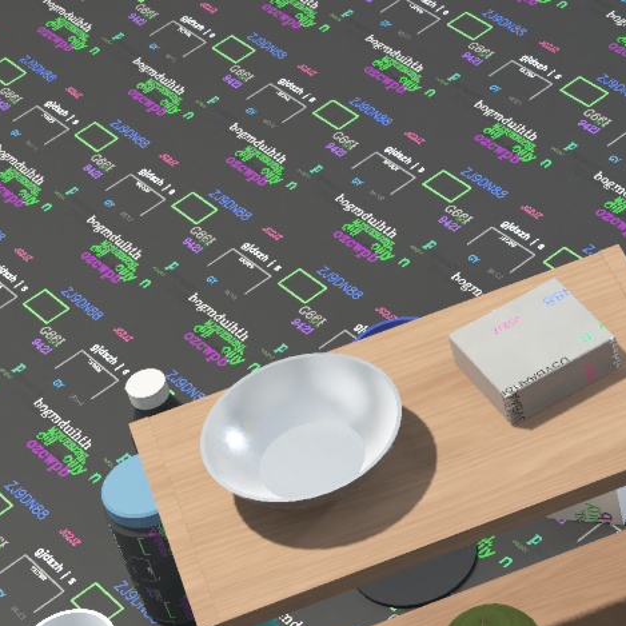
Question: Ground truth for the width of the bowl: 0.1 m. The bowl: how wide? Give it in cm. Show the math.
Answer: Actual size = 10.0 cm (from the question)
No estimate is needed, so the answer is 10.0 cm.
